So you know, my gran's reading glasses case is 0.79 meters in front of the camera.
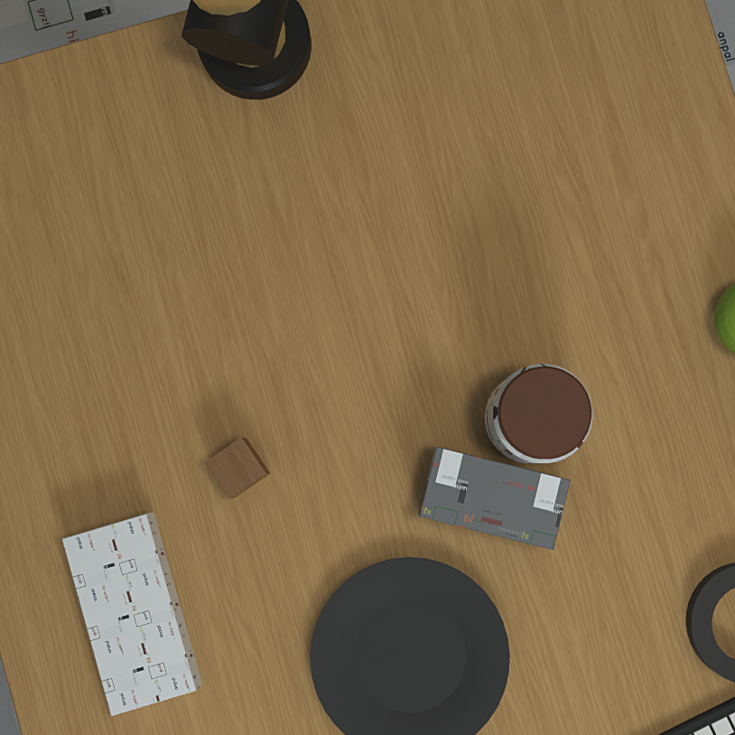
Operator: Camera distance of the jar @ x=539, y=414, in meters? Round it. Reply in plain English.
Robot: 1.11 meters from the camera.
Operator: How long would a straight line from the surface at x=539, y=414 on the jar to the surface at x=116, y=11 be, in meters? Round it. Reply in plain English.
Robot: Somewhere around 1.45 meters.
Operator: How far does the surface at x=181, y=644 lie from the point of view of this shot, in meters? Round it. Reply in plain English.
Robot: About 1.2 meters.
